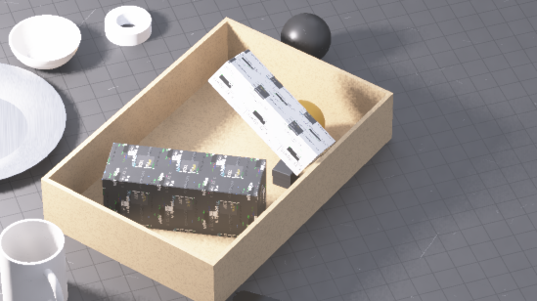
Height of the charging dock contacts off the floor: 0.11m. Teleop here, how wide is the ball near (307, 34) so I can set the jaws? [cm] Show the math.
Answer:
Distance from the camera ~ 376.7 cm
Opposite edges: (286, 22), (330, 43)
Apparent size = sqrt((330 - 286)**2 + (43 - 22)**2) = 49 px
Focal length ~ 2900 px
True size = distance from the camera * apparent size / focal length = 376.7 * 49 / 2900 = 6.4 cm
